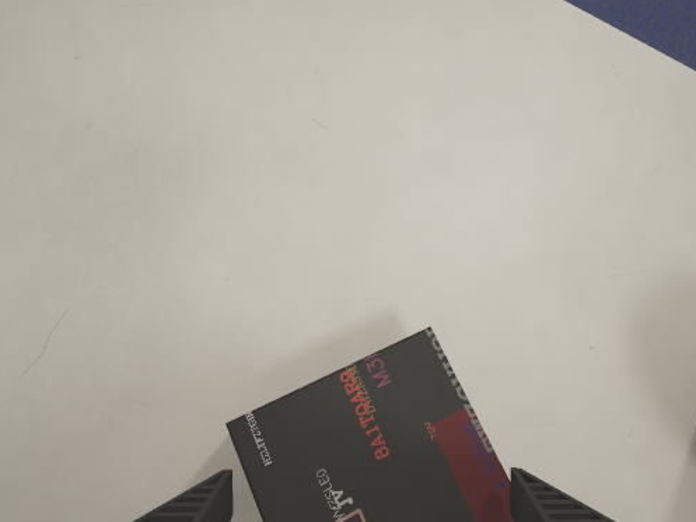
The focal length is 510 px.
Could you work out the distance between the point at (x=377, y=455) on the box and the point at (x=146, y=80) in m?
0.176

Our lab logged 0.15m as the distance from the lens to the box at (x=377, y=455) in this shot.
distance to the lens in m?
0.15

